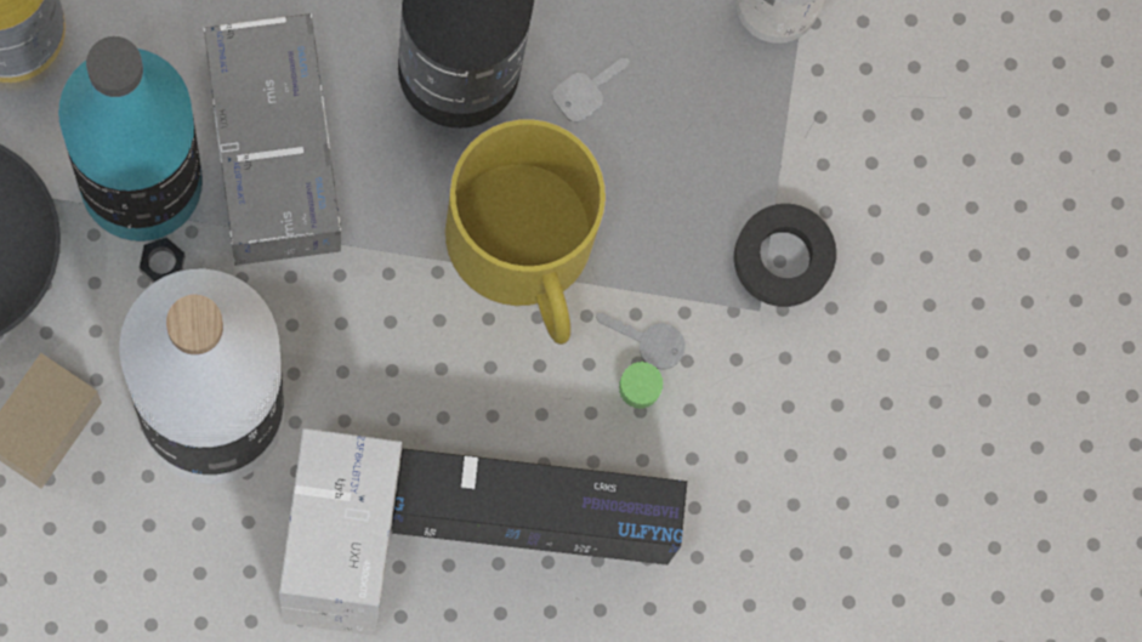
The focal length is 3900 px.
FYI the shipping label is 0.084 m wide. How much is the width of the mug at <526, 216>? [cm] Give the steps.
Depth ≈ 239.3 cm
Opposite edges: (448, 205), (592, 243)
Apparent size = √((592 − 448)² + (243 − 205)²) = 149 px
Actual size = depth × apparent size / focal length = 239.3 × 149 / 3900 = 9.1 cm
